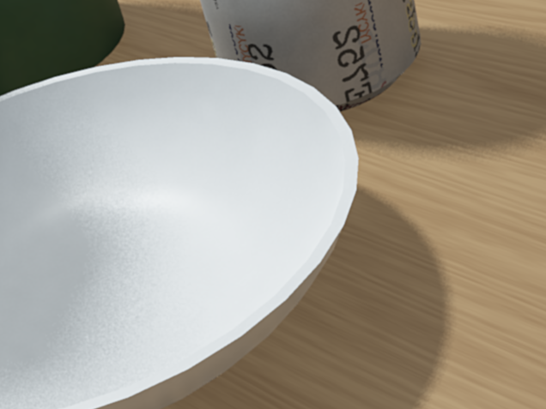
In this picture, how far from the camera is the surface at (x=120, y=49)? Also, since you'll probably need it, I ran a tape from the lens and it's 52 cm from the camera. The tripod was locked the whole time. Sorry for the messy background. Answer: 52 cm
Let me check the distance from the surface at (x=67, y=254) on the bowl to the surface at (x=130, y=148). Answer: approximately 4.5 cm
